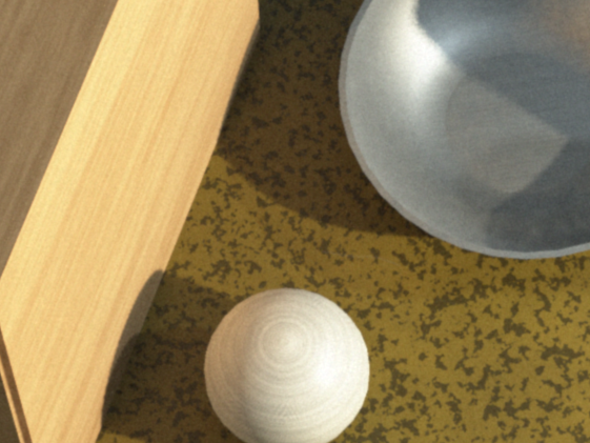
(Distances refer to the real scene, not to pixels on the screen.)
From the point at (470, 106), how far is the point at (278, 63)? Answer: 0.09 m
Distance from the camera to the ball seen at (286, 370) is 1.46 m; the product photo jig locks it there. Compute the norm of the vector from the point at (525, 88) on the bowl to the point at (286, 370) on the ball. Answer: 0.2 m
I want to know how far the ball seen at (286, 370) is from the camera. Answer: 1.46 m
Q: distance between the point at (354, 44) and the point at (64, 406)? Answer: 0.22 m
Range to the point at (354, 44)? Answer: 1.54 m
